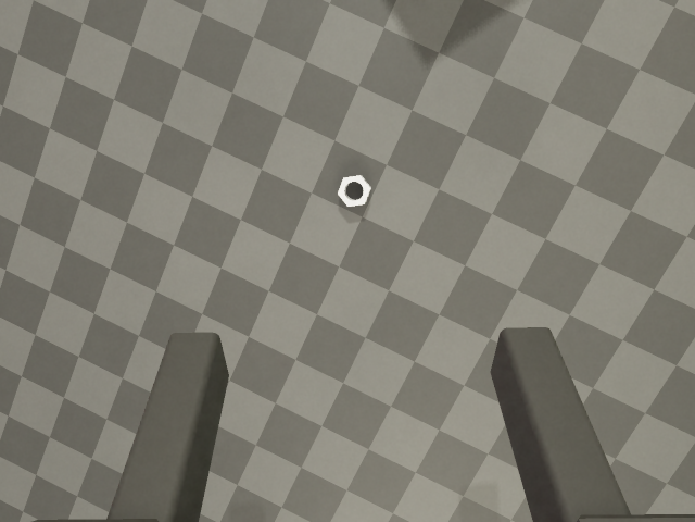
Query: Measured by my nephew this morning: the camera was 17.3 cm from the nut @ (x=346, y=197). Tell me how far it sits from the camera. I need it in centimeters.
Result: 17.3
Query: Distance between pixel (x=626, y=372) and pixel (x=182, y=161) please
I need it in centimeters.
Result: 16.9
